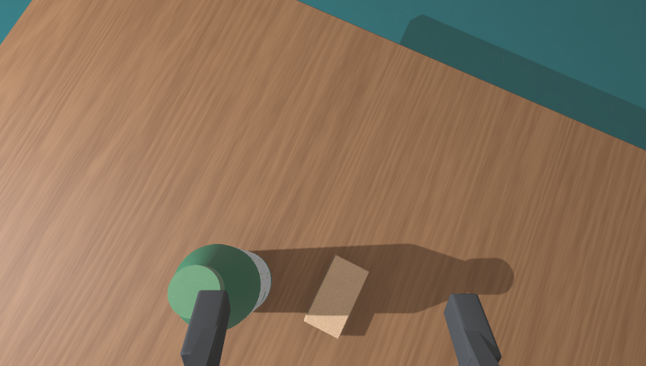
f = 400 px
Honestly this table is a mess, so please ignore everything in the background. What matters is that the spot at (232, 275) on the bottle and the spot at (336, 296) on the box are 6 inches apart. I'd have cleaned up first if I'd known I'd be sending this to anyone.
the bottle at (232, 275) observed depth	10.2 inches.
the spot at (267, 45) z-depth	18.2 inches.
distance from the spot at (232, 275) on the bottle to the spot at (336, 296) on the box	6 inches.
